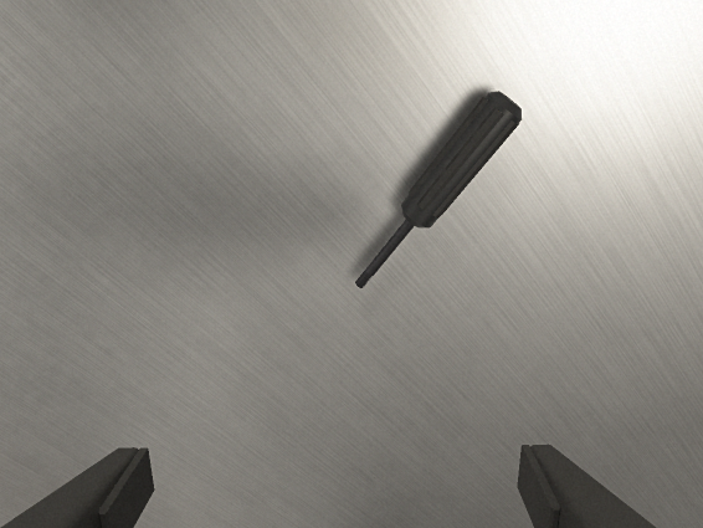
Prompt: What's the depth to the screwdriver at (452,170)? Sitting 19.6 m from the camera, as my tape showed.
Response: I think there's been a mix-up: it looks like 19.6 cm, not 19.6 m.

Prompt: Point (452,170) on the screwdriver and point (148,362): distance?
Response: 21.7 cm

